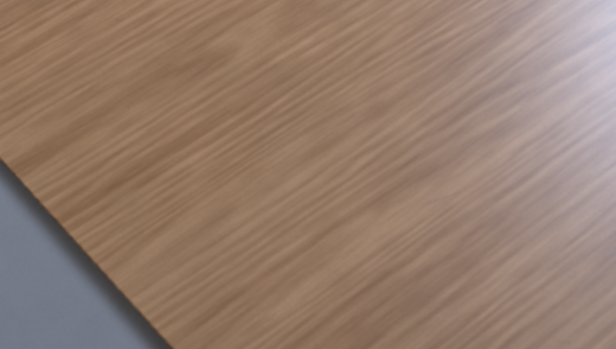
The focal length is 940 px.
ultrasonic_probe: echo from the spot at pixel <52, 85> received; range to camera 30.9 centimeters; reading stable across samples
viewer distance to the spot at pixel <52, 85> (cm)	30.9
